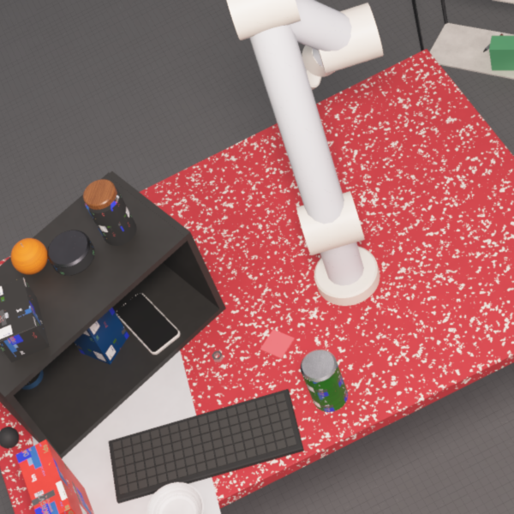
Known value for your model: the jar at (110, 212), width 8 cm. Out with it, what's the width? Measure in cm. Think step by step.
Physical span ≈ 8.0 cm (given)
There's nothing to calculate: the width is 8.0 cm.
